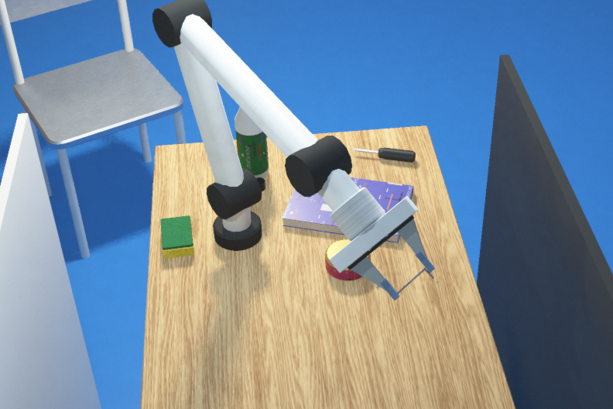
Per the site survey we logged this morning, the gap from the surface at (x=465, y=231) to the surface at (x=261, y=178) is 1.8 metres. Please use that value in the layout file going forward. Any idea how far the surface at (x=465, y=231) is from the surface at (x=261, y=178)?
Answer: 1.8 metres
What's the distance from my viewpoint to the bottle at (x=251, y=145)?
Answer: 2.69 metres
